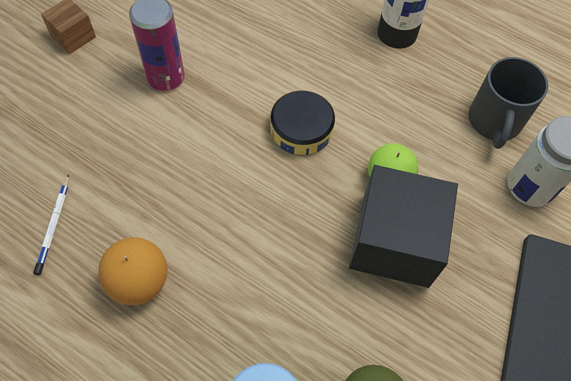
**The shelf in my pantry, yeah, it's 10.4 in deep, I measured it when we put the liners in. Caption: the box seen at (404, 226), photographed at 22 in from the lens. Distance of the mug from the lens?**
27.2 in

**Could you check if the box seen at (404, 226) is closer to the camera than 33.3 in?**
yes

